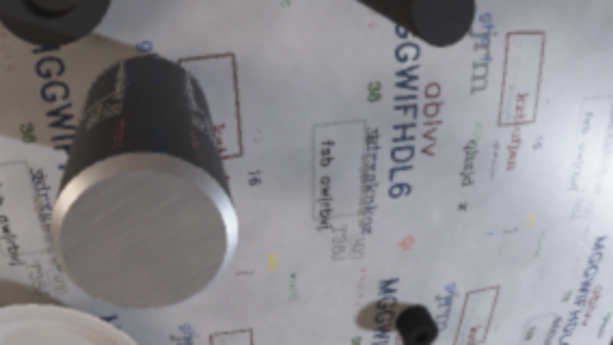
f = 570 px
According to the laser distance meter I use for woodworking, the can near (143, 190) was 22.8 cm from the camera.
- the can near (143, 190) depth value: 22.8 cm
